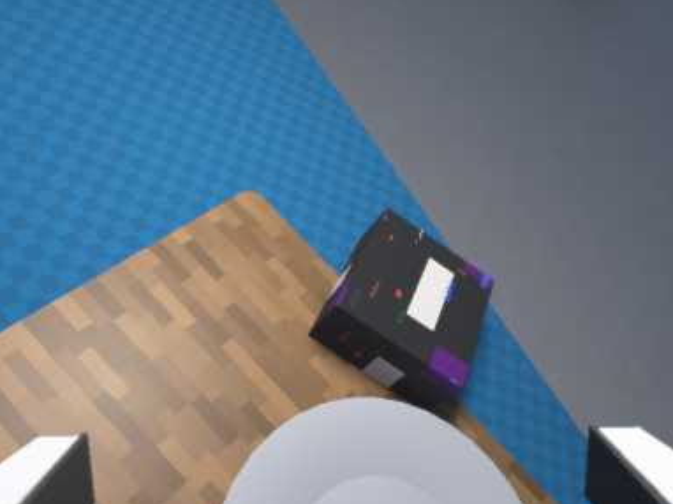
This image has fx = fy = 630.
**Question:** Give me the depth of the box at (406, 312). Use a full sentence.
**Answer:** Measured from the camera, the box at (406, 312) is 499 mm away.

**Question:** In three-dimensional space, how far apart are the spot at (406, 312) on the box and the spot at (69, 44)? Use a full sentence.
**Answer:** As the crow flies, the spot at (406, 312) on the box to the spot at (69, 44) is 383 mm.

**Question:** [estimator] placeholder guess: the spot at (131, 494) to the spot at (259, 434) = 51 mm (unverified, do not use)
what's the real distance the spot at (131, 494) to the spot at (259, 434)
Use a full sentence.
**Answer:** Measured point to point, the spot at (131, 494) and the spot at (259, 434) are 96 mm apart.

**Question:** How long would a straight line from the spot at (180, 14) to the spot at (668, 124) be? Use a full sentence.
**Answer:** In the real scene, the spot at (180, 14) and the spot at (668, 124) are separated by 2445 mm, point to point.

